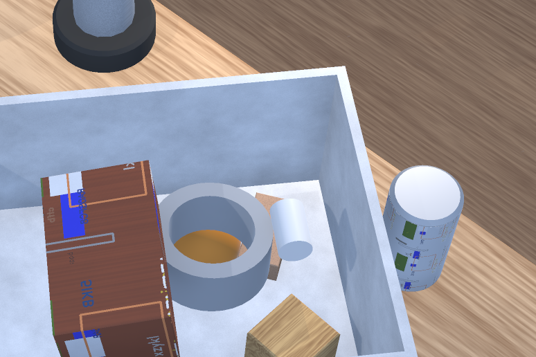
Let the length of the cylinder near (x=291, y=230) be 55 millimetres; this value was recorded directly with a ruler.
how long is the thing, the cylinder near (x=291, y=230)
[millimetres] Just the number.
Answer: 55
